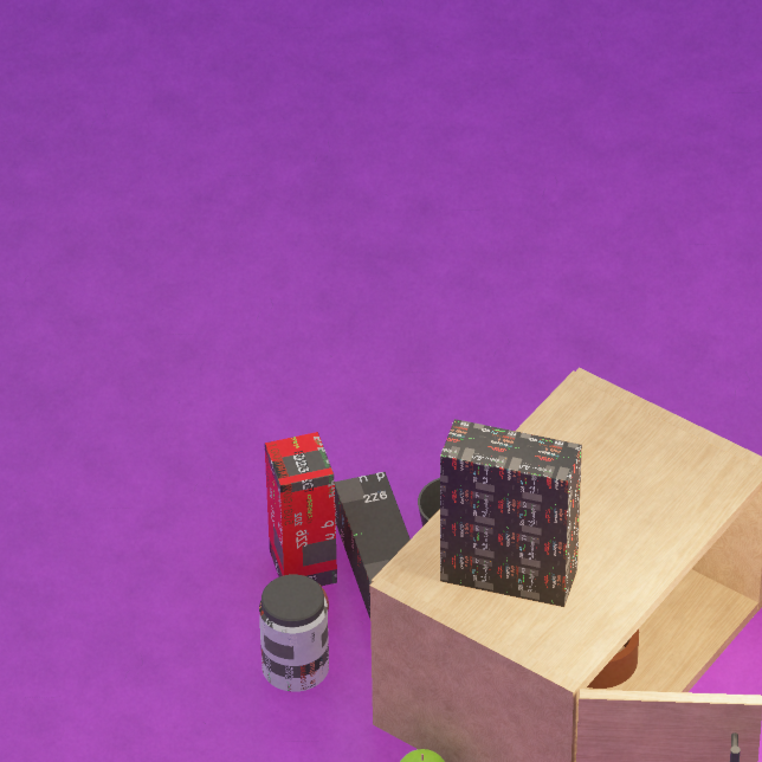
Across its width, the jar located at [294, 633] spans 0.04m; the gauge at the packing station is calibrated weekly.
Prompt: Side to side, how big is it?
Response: 0.04m

